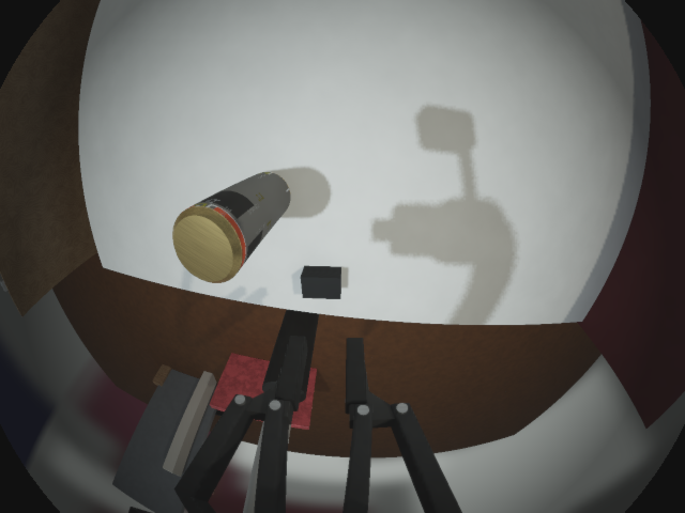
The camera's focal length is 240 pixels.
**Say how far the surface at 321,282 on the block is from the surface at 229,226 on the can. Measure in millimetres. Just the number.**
155

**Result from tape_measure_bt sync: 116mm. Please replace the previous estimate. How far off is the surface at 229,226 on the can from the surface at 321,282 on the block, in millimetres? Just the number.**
116

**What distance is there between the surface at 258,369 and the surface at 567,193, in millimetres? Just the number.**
1445

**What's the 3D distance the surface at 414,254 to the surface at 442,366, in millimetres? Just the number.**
1361

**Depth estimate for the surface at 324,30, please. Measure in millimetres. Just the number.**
118

